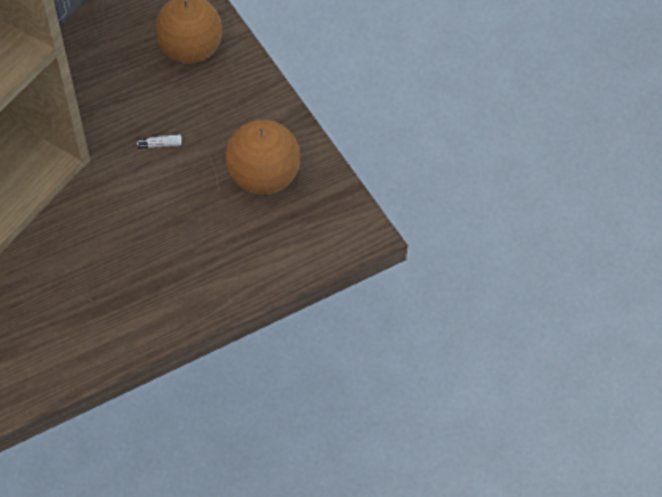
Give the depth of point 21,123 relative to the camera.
1.27 meters.
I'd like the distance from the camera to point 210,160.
Around 1.27 meters.
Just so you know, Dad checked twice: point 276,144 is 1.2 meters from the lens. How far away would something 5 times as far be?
Going by the figure you gave, it's 6 meters.
